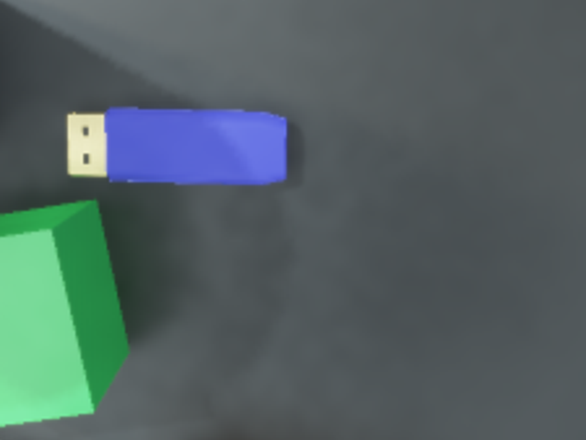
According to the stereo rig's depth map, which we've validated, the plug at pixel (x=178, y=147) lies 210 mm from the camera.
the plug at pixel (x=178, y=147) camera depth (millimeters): 210
